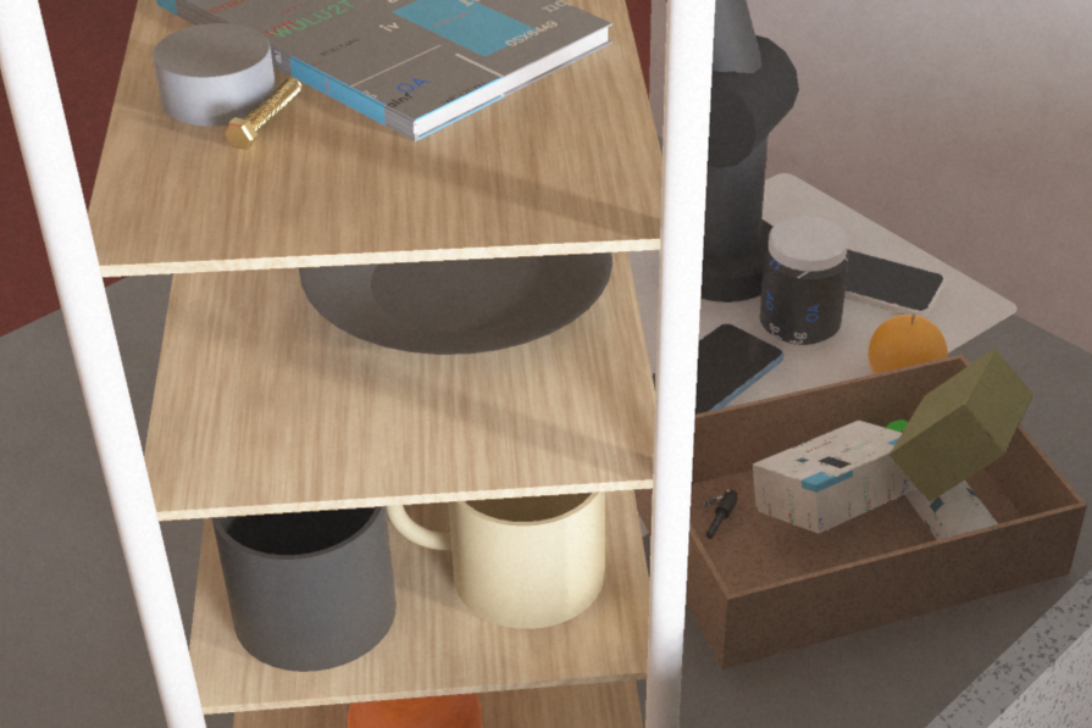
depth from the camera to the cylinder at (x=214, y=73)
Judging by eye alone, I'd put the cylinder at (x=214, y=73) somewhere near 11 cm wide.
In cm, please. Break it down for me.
Real span ≈ 5.1 cm
Opposite edges: (157, 83), (272, 66)
Span in pixels = √((272 − 157)² + (83 − 66)²) = 116 px
Focal length ≈ 1690 px
Depth = focal length × real span ÷ span in pixels = 1690 × 5.1 ÷ 116 = 74.3 cm
